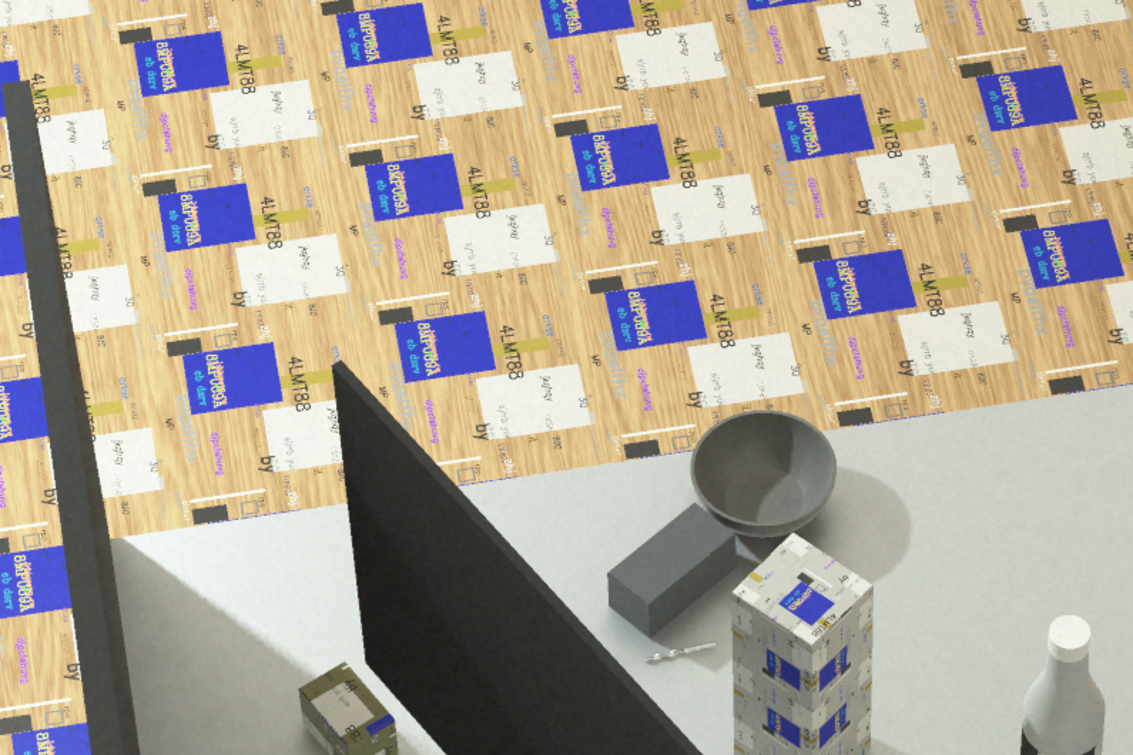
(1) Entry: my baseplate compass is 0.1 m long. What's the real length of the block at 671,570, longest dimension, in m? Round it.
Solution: 0.1
